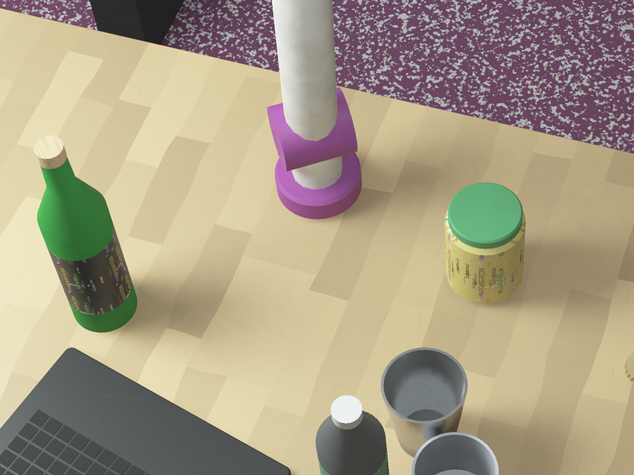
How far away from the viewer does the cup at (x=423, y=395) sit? Roughly 1.72 meters.
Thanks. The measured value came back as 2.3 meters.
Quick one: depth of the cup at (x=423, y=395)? That's 2.3 meters.
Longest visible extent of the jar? It's 0.19 meters long.
